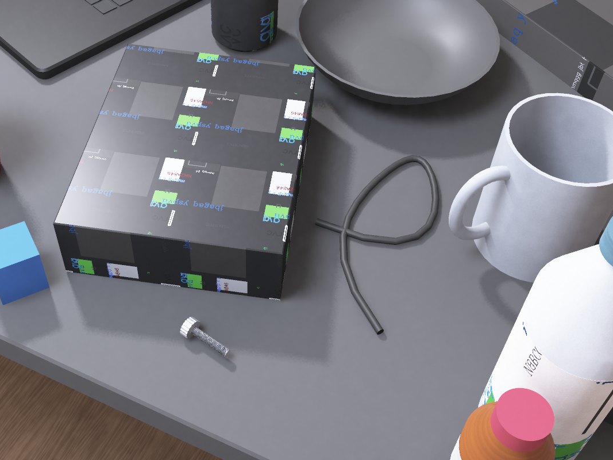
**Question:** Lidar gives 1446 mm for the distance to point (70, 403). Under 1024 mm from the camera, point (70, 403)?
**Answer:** No

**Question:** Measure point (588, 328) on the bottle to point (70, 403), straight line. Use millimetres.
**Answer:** 1137 mm

